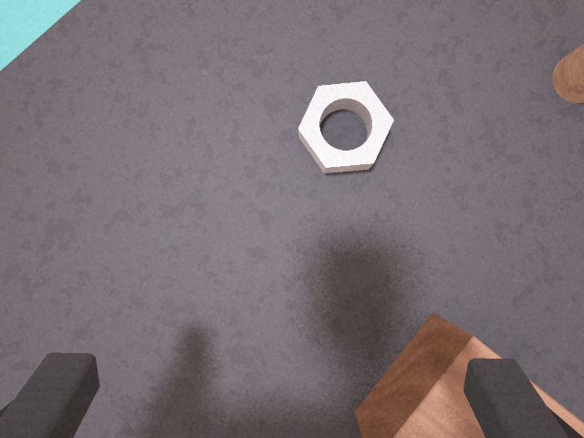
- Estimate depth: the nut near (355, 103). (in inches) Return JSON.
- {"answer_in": 7.8}
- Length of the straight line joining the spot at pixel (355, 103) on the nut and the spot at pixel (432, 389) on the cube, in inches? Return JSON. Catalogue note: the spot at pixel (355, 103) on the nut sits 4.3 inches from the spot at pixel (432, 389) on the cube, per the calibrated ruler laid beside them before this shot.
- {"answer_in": 4.3}
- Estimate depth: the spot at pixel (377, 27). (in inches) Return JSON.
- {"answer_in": 8.4}
